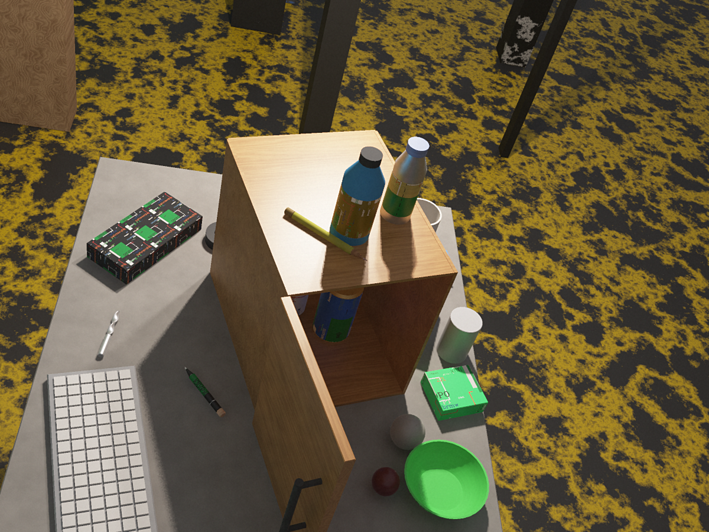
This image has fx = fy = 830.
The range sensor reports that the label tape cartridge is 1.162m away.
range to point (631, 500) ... 2.319m
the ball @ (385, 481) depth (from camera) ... 1.216m
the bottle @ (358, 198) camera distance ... 1.101m
